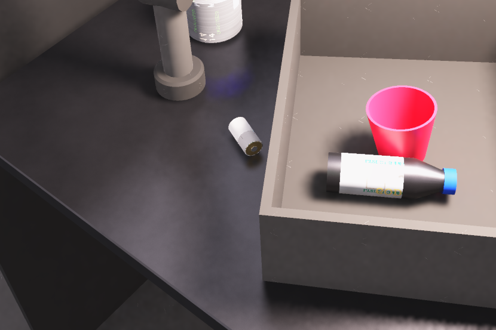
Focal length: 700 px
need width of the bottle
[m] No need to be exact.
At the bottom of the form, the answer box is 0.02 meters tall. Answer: 0.05 meters.
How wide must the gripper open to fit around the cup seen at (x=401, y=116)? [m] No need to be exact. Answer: 0.08 meters.
